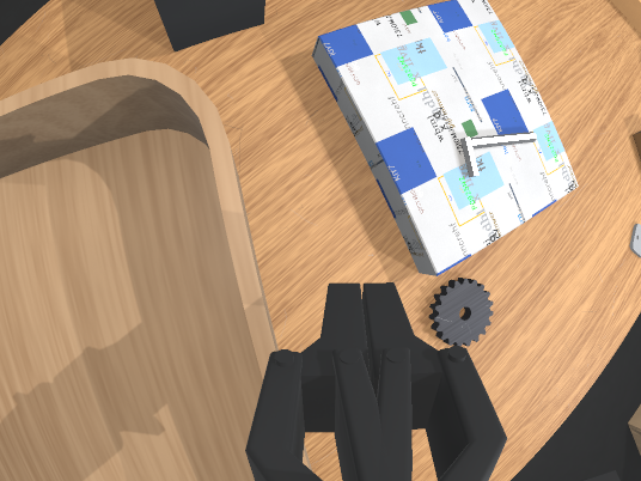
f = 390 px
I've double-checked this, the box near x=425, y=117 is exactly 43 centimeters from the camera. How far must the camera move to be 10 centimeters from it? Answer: 33 centimeters
